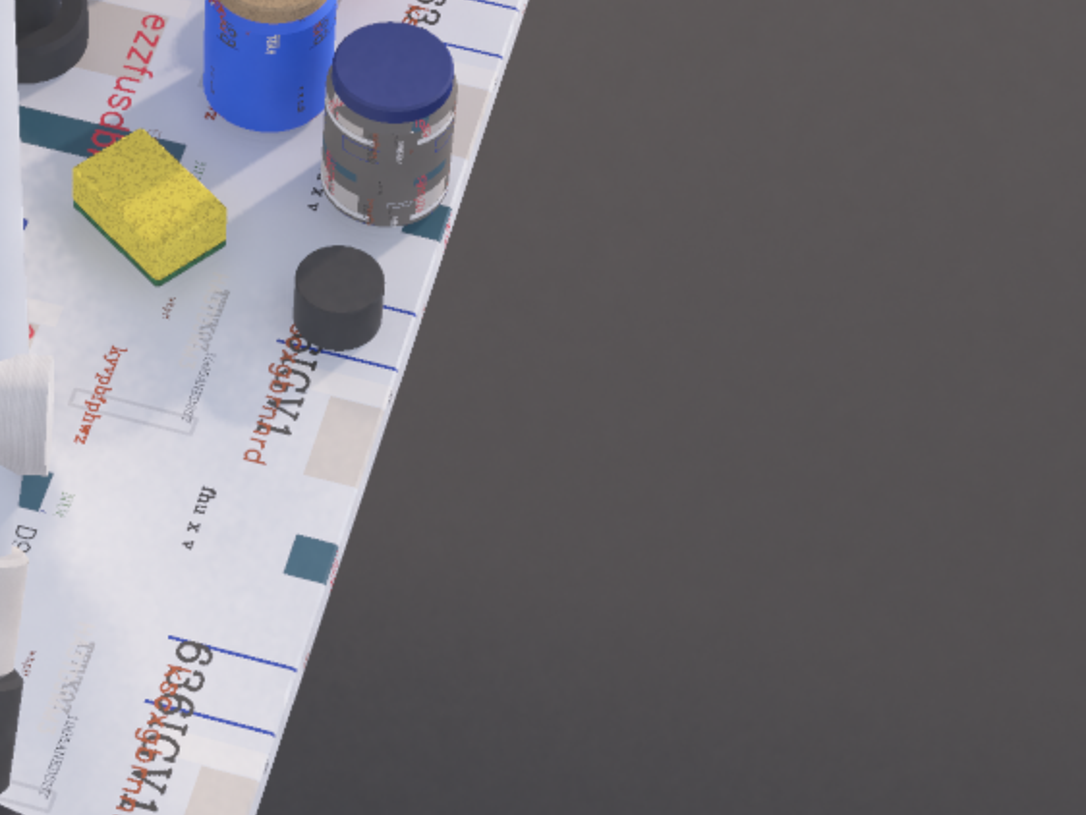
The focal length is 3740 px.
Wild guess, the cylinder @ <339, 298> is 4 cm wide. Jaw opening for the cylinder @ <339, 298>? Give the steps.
Distance: about 232.9 cm
Opposite edges: (294, 298), (383, 298)
Size in the image = 383 - 294 = 89 px
Physical size = distance * size in the image / focal length = 232.9 * 89 / 3740 = 5.5 cm
